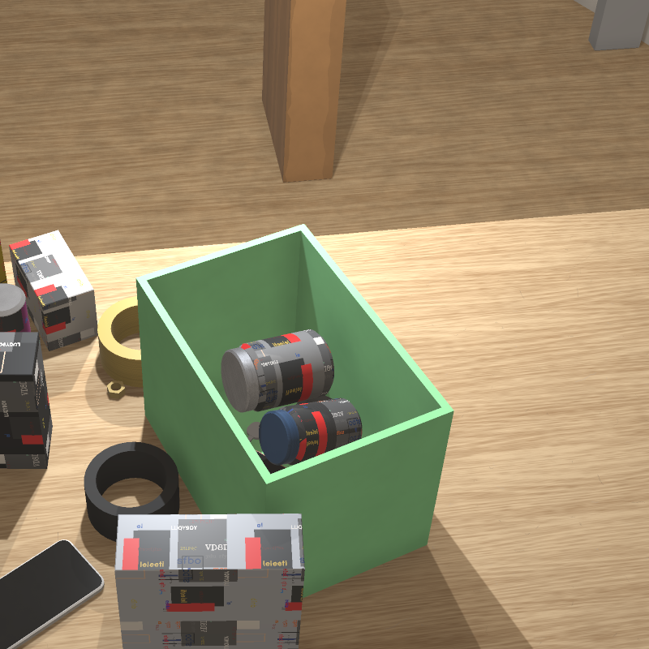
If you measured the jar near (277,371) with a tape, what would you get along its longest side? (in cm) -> I'd put the jar near (277,371) at 12cm.
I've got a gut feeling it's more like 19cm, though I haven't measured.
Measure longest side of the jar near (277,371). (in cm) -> Around 12cm long.
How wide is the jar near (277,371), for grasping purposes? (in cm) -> The jar near (277,371): about 7cm.
